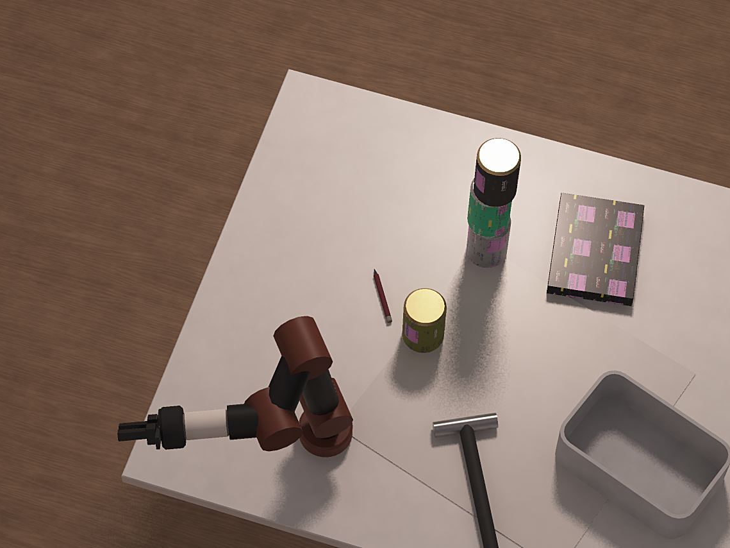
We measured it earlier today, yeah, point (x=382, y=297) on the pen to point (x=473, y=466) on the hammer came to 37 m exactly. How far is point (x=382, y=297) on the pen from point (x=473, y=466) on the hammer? Roughly 37 cm. The 37 m figure must have the wrong number or unit.
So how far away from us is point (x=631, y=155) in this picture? 484 cm
